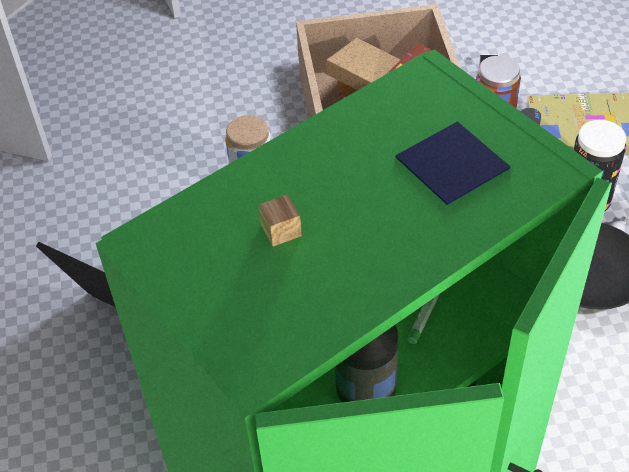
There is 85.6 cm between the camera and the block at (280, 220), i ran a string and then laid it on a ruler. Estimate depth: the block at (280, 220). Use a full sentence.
The block at (280, 220) has a depth from the camera of 85.6 cm.
